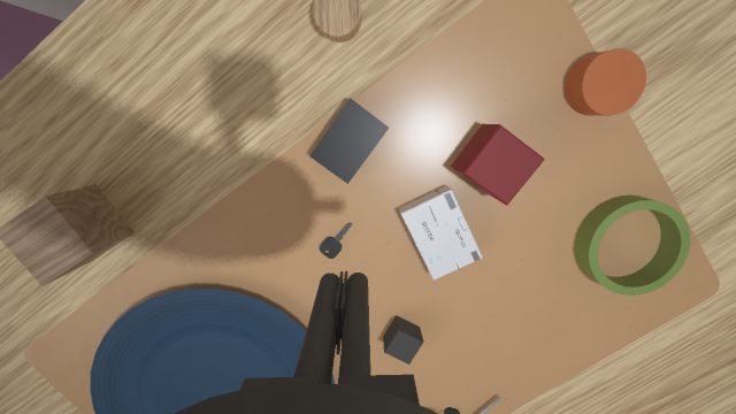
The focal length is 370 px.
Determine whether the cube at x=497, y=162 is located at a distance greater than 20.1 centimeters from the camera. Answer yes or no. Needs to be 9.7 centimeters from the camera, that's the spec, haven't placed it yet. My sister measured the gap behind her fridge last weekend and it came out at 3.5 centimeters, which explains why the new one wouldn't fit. Yes
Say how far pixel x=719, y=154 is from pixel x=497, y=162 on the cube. 23 centimeters
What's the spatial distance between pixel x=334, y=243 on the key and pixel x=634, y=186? 29.2 centimeters
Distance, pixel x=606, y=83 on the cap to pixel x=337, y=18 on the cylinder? 22.6 centimeters
